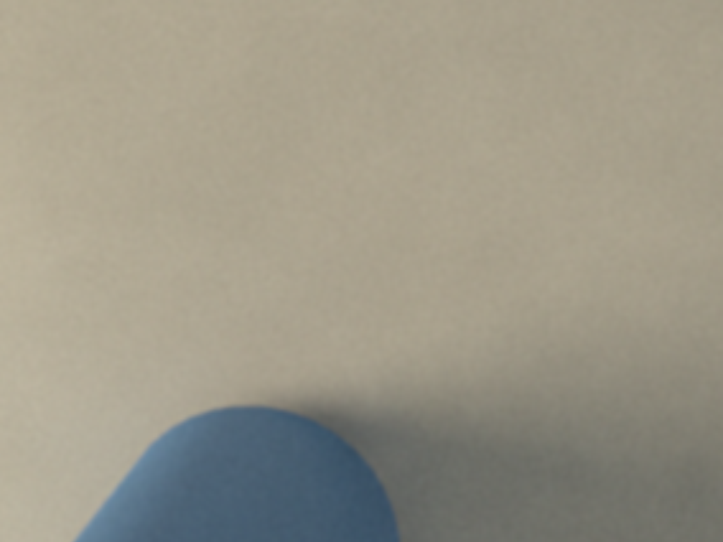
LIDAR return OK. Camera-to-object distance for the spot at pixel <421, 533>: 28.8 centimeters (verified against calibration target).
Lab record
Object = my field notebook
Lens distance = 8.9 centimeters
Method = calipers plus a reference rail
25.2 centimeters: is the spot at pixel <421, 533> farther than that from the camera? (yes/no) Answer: Yes
